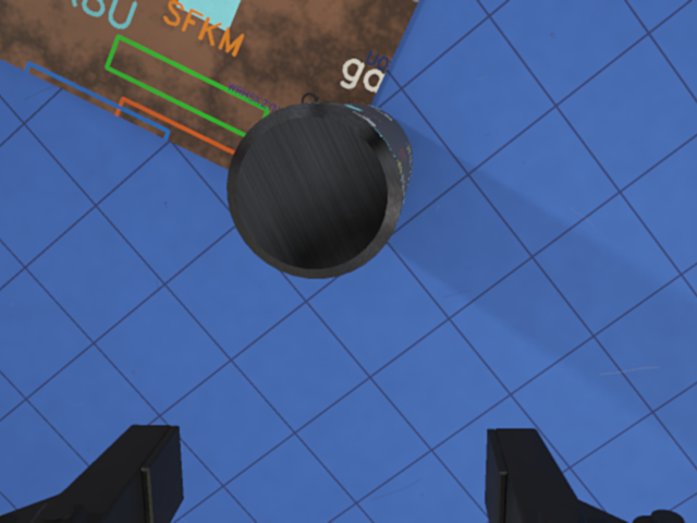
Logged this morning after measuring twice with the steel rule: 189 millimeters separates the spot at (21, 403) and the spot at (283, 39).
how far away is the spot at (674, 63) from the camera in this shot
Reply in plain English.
The spot at (674, 63) is at a depth of 248 millimeters.
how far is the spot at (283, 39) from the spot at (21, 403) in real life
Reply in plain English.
The vector from the spot at (21, 403) to the spot at (283, 39) has a length of 189 millimeters.
